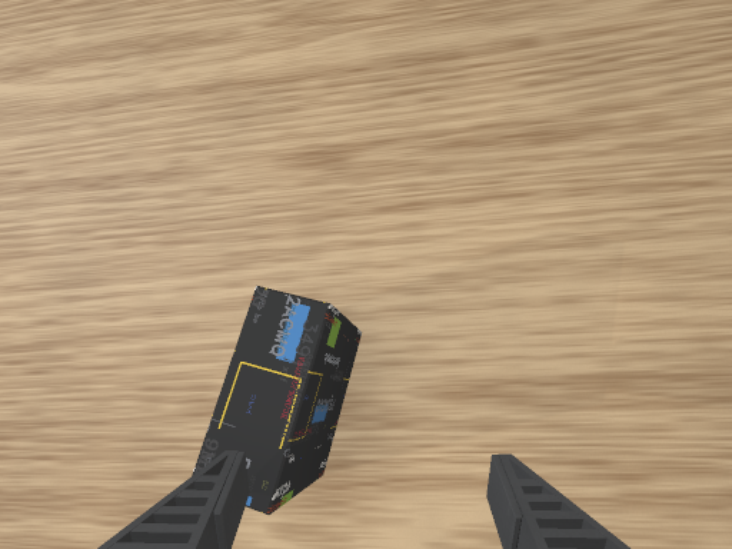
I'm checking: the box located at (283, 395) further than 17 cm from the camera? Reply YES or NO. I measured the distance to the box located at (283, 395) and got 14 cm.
NO
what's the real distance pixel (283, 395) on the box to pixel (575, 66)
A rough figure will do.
Approximately 24 cm
